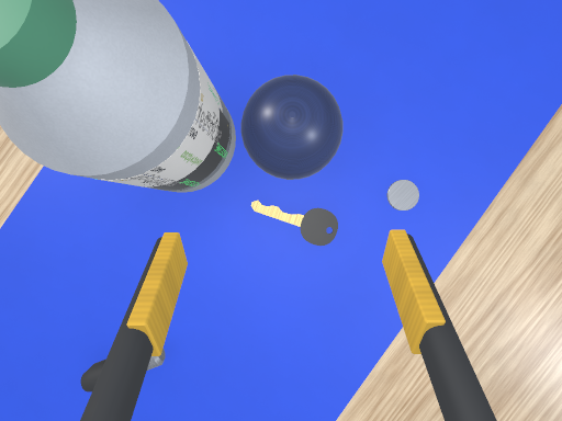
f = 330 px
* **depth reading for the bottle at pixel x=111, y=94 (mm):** 89
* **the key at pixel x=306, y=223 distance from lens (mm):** 196
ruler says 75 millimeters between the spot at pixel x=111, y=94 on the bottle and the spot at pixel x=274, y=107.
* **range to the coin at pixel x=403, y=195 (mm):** 197
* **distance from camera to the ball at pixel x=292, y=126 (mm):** 148
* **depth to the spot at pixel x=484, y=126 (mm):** 198
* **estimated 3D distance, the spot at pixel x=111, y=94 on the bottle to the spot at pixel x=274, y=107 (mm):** 75
